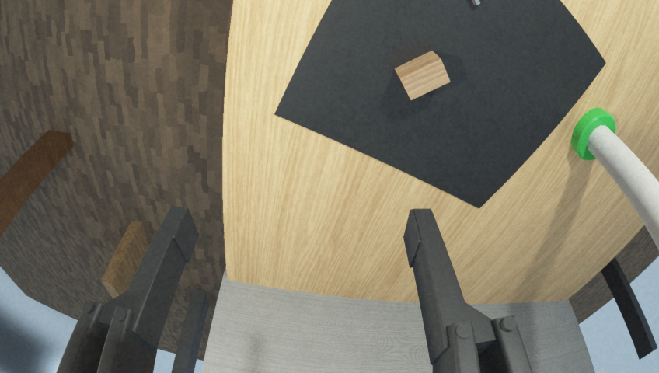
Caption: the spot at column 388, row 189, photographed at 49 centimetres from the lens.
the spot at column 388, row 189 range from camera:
49 centimetres
